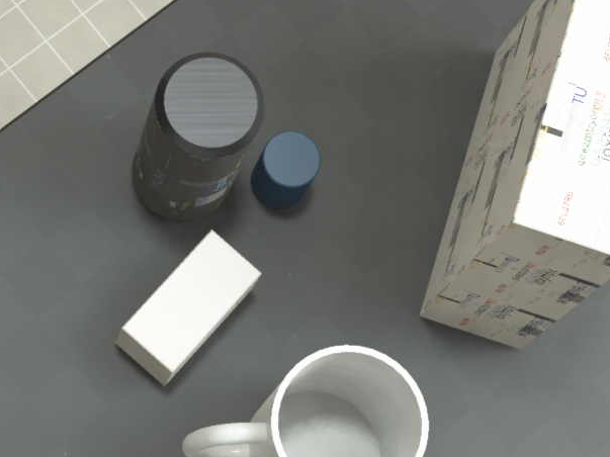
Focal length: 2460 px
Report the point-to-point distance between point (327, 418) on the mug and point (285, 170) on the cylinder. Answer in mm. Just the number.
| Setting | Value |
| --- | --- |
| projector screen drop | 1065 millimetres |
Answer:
132
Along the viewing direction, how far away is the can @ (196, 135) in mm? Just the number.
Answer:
1171
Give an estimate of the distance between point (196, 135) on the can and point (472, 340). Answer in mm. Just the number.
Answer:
222
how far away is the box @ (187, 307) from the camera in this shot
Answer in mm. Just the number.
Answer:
1247
